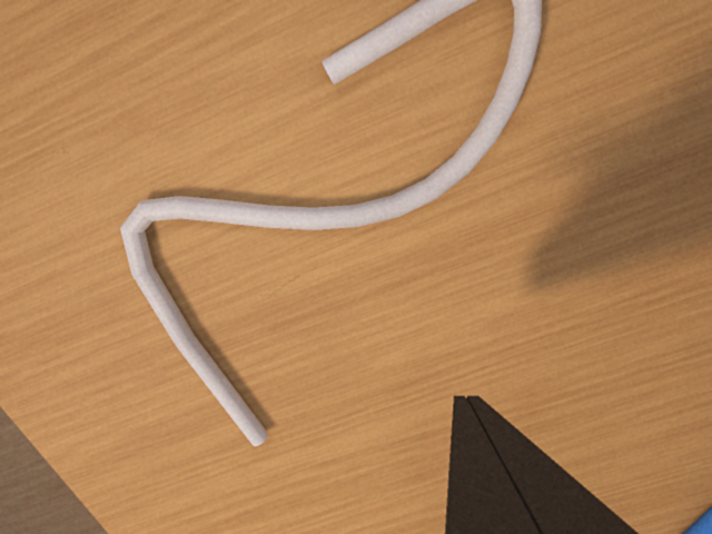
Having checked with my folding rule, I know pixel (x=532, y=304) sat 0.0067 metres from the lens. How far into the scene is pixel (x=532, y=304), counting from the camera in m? Roughly 0.152 metres. The 0.0067 metres figure must have the wrong number or unit.
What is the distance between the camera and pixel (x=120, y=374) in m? I'd say 0.162 metres.
